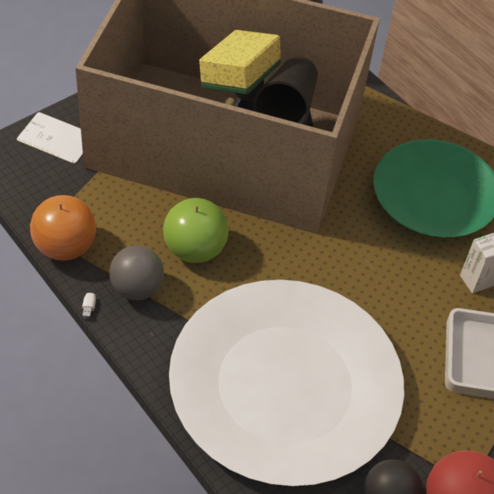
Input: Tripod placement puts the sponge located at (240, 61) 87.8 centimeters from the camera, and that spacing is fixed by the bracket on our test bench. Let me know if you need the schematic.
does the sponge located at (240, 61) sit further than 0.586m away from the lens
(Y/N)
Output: Y
